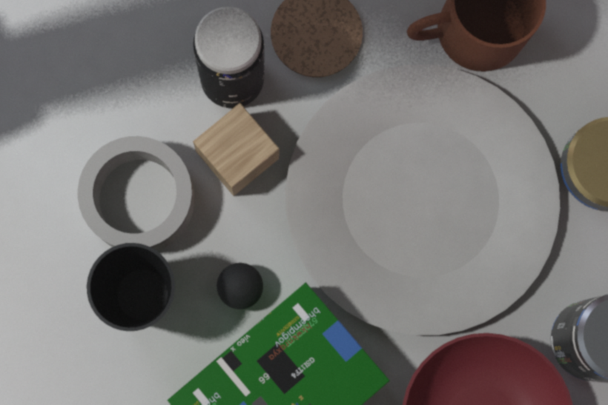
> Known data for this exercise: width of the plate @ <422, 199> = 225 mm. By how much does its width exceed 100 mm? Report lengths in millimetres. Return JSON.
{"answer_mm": 125}
